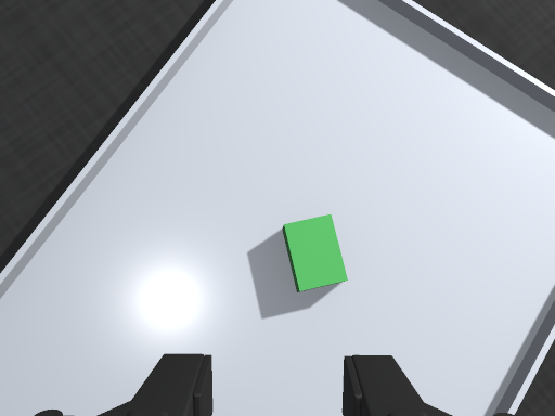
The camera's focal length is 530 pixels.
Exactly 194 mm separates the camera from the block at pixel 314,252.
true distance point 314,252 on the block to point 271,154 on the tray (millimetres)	44
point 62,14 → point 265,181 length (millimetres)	110
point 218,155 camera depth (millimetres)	210
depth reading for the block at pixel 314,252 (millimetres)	194
